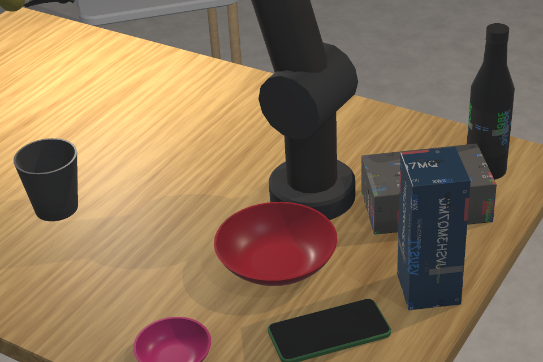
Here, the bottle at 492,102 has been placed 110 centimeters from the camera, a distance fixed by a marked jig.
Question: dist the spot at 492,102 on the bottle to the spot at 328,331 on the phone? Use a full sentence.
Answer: Between the spot at 492,102 on the bottle and the spot at 328,331 on the phone, the distance is 31 centimeters.

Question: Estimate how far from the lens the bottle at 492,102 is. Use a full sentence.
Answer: The bottle at 492,102 has a depth from the camera of 110 centimeters.

